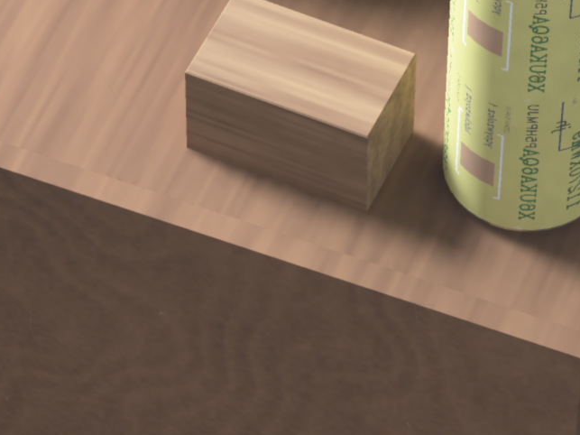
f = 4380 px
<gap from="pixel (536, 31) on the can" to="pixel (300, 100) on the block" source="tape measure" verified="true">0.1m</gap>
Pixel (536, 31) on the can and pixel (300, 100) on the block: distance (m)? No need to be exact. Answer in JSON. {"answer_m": 0.1}
